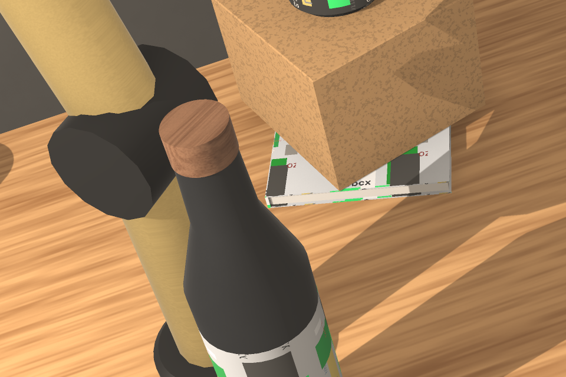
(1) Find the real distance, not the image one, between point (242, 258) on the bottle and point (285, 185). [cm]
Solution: approx 26.4 cm
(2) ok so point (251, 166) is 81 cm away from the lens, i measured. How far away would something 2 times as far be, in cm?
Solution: That would be 162 cm.
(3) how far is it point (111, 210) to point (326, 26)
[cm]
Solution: Straight line: 23.7 cm.
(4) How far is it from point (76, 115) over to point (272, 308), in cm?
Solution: 12.4 cm
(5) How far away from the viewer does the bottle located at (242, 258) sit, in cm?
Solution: It's 51.1 cm away.
